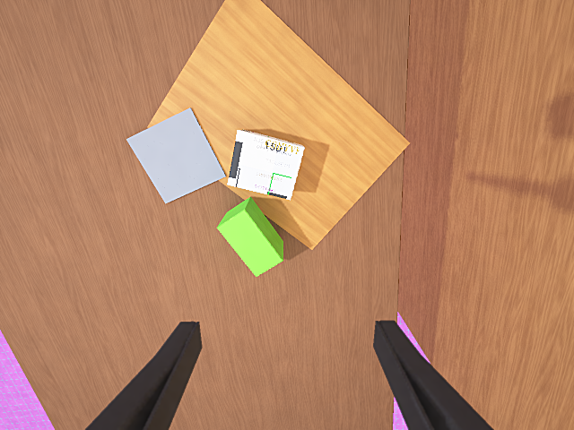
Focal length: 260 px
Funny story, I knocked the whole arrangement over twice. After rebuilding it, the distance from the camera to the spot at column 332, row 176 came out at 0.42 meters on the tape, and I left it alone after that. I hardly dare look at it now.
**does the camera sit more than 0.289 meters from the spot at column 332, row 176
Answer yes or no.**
Yes

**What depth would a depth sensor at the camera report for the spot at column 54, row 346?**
0.522 meters

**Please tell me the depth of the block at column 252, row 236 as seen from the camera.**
0.372 meters

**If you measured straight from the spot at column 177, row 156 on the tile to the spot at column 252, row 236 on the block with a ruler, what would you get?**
0.174 meters

